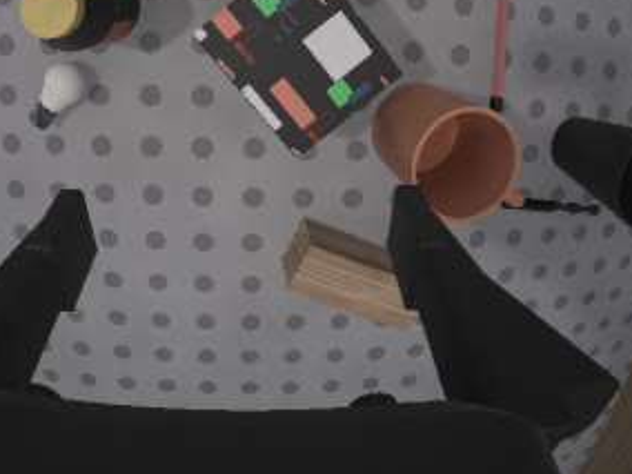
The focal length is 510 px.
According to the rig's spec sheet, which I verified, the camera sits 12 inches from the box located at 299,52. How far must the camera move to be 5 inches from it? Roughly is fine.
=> 7 inches
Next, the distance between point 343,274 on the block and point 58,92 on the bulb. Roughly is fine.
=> 11 inches
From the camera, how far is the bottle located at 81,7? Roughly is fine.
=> 10 inches
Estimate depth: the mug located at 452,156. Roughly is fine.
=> 18 inches
